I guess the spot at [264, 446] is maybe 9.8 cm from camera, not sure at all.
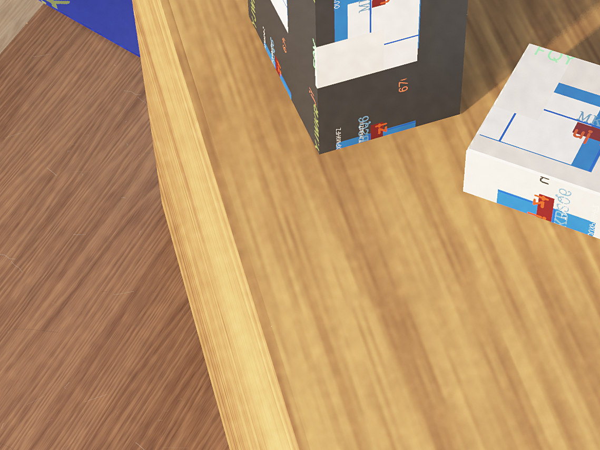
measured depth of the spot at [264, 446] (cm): 70.8
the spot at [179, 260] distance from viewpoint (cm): 101.2
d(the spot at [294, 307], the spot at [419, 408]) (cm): 6.8
